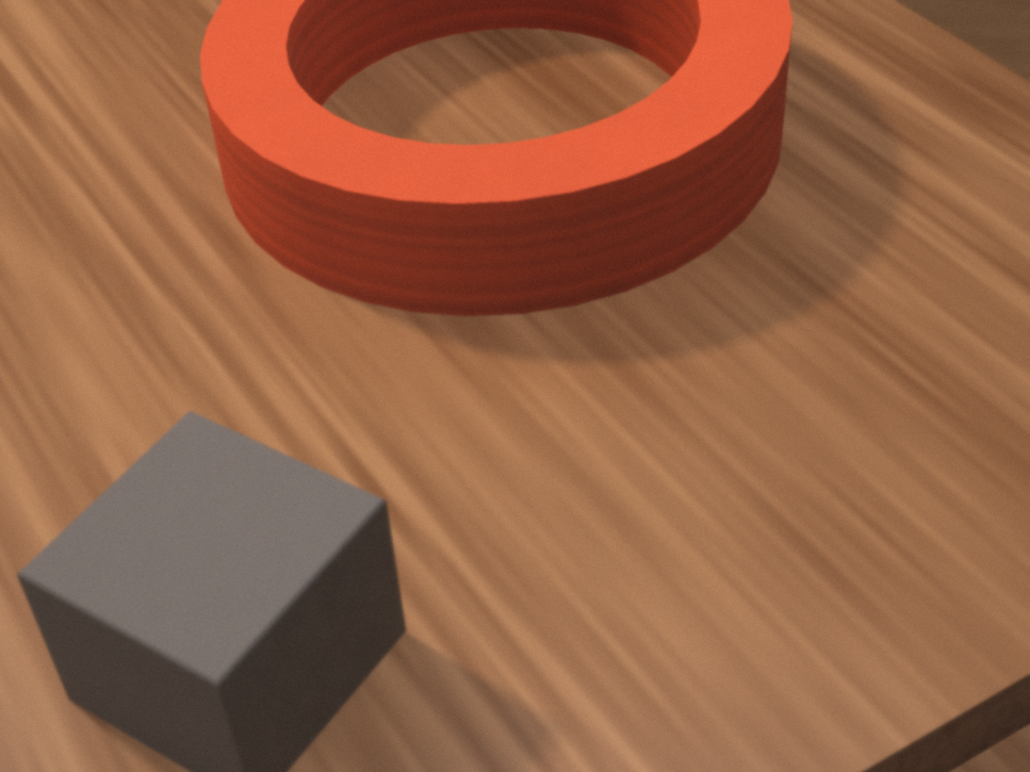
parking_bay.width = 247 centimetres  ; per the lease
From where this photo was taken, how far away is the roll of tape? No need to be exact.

26 centimetres

